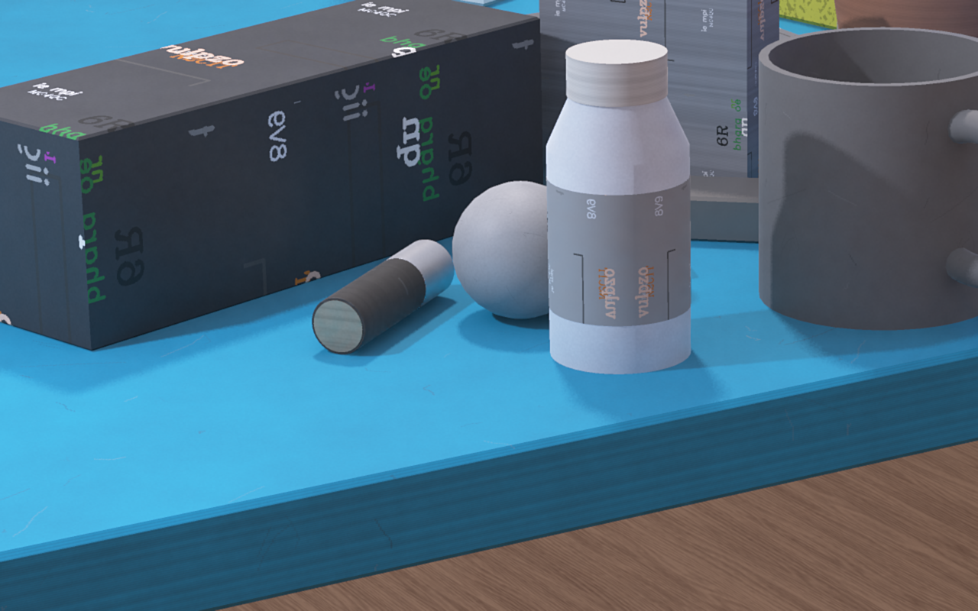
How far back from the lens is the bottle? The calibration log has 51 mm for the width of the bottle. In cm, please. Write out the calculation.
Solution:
True size = 5.1 cm (your figure)
Endpoints: (547, 206), (690, 206)
Apparent size = 690 - 547 = 143 px
Focal length ≈ 3530 px
Distance = focal length × true size / apparent size = 3530 × 5.1 / 143 = 125.9 cm
